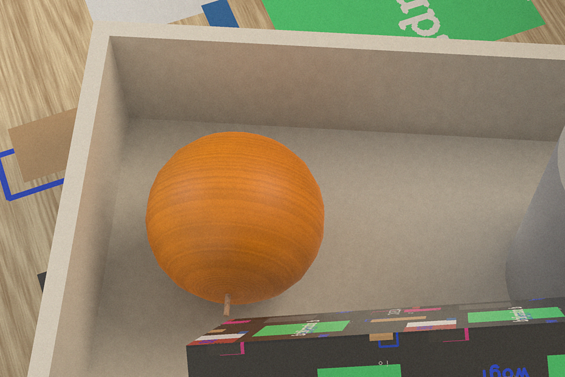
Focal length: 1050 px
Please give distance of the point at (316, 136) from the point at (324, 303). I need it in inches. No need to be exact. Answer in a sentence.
A string stretched from the point at (316, 136) to the point at (324, 303) would measure 4 in.

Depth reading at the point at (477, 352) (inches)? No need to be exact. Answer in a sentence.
The point at (477, 352) is at a depth of 13 in.

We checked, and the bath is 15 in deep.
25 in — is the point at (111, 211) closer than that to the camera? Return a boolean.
True

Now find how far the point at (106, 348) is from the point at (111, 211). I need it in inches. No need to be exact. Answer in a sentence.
A string stretched from the point at (111, 211) to the point at (106, 348) would measure 3 in.

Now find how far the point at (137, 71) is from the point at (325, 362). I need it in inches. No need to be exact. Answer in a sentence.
As the crow flies, the point at (325, 362) to the point at (137, 71) is 9 in.

